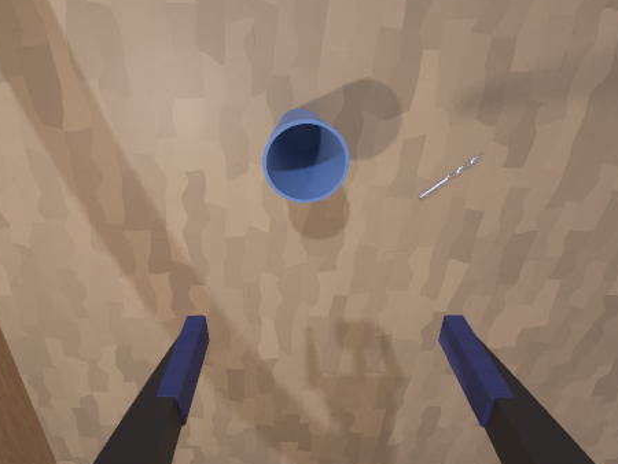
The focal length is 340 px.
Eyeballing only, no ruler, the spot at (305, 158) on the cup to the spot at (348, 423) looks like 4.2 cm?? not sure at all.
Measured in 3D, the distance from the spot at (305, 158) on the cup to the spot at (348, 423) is 48.6 cm.
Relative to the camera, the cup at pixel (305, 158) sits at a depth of 34.4 cm.
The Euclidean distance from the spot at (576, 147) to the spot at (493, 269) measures 16.9 cm.
